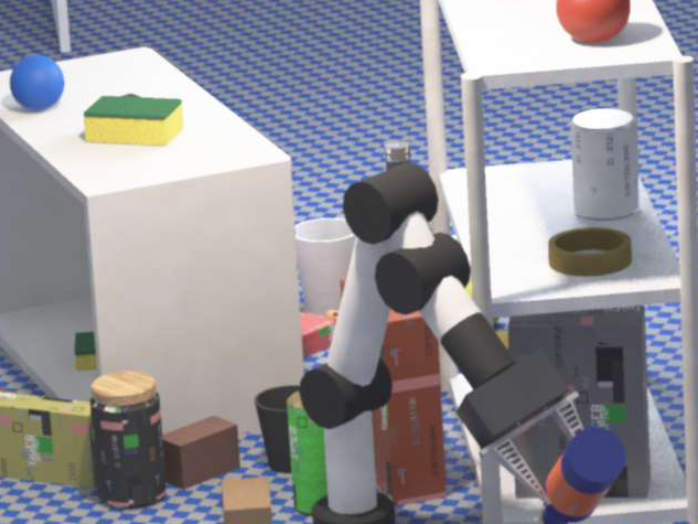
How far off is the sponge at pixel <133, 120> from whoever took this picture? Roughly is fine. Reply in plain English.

The camera sees the sponge at pixel <133, 120> at a depth of 515 centimeters.

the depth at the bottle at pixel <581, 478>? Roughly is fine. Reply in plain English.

The distance from the camera to the bottle at pixel <581, 478> is 450 centimeters.

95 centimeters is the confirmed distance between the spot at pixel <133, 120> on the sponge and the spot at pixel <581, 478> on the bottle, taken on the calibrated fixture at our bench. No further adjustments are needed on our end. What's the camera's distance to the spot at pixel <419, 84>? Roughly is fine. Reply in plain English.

In camera coordinates, the spot at pixel <419, 84> has a depth of 671 centimeters.

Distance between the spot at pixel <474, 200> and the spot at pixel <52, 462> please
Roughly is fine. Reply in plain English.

Measured in 3D, the distance from the spot at pixel <474, 200> to the spot at pixel <52, 462> is 69 centimeters.

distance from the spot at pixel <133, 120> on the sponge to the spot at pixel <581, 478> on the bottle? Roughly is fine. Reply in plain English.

From the spot at pixel <133, 120> on the sponge to the spot at pixel <581, 478> on the bottle it is 95 centimeters.

